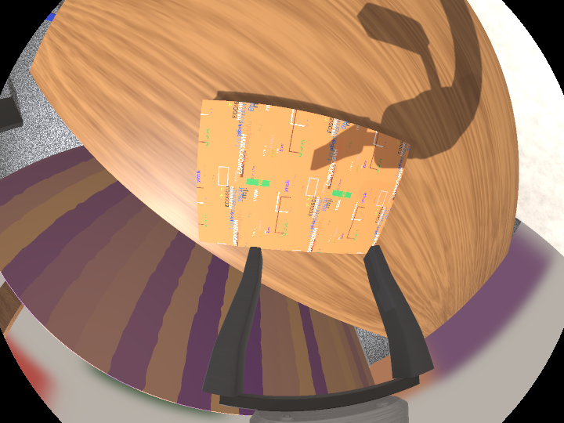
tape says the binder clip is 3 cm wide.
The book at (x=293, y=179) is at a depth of 16 cm.
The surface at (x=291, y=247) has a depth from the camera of 19 cm.
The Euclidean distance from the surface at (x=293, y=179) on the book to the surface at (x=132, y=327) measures 37 cm.
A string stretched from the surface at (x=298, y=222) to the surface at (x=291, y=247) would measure 3 cm.
